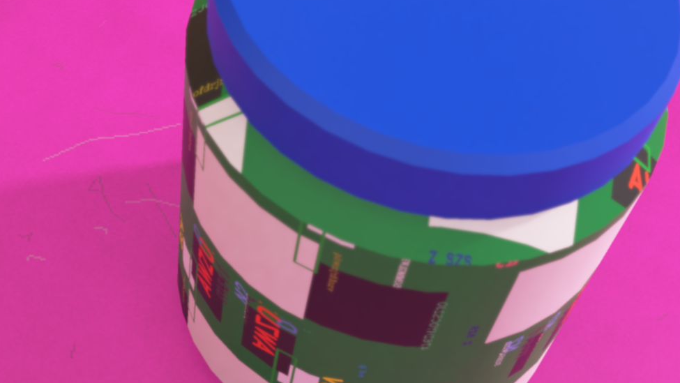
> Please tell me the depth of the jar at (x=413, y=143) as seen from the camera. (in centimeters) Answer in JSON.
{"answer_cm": 15.1}
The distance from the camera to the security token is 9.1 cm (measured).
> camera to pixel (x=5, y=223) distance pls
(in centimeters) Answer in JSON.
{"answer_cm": 24.7}
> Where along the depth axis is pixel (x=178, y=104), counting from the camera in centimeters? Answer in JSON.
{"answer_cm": 27.2}
